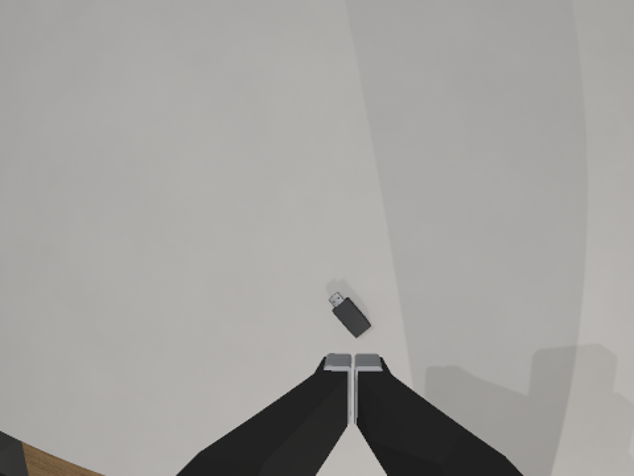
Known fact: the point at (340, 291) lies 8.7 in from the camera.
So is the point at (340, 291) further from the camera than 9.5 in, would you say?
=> No.
